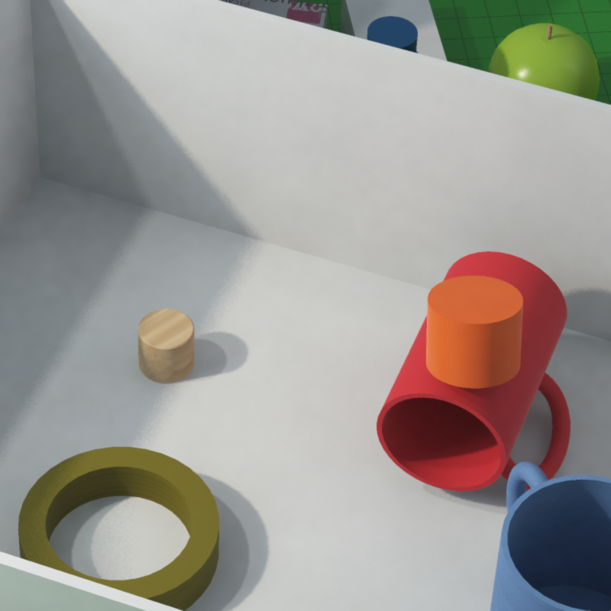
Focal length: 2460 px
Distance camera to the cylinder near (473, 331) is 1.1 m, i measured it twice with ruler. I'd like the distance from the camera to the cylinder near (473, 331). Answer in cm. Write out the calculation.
Depth = 110.0 cm (as stated)
Answer: 110.0 cm
